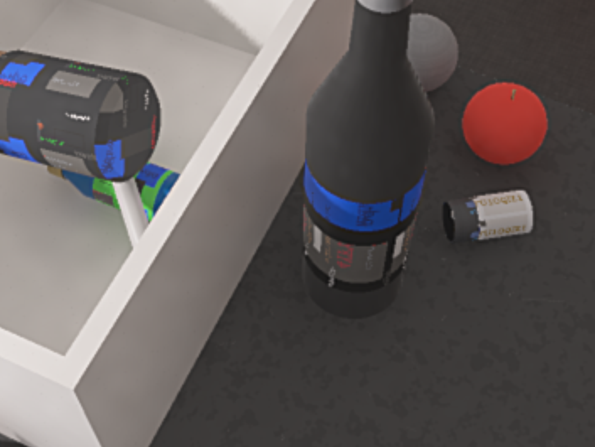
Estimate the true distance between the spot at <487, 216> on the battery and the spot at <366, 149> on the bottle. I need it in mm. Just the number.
208
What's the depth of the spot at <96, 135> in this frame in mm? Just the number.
598
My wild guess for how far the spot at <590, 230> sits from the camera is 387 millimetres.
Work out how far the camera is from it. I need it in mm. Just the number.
712
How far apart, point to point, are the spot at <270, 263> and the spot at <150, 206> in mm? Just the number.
101
